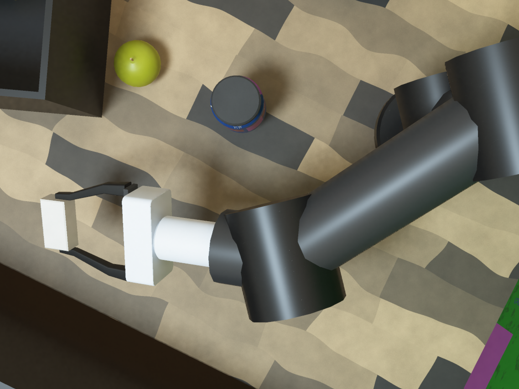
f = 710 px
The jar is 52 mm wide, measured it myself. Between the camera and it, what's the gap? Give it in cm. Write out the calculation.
True size ~ 5.2 cm, as given
Edge pixels: (212, 112), (262, 96)
Size in pixels = sqrt((262 - 212)**2 + (112 - 96)**2) = 52 px
Distance = focal length * true size / size in pixels = 710 * 5.2 / 52 = 71.0 cm
